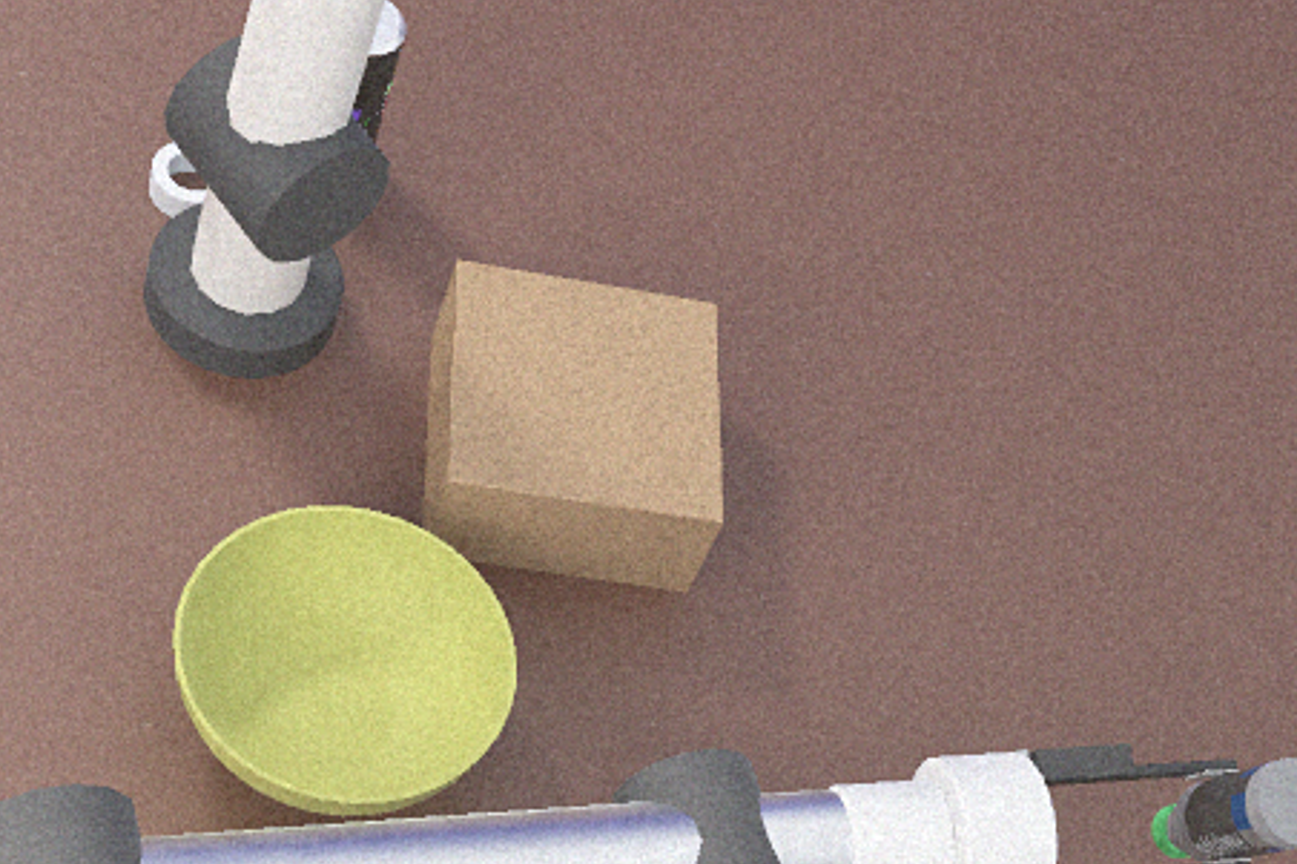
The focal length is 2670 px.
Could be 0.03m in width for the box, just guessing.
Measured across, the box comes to 0.17m.
